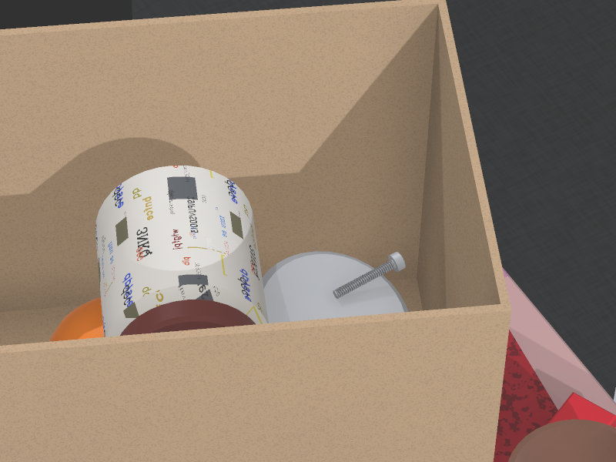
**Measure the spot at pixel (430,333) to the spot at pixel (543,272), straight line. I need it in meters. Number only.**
1.4

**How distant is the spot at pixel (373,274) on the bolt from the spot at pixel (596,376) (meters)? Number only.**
1.2

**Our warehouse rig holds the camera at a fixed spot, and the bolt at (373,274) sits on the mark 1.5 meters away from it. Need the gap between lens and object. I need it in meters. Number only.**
1.5

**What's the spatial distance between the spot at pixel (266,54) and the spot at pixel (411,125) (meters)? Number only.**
0.1

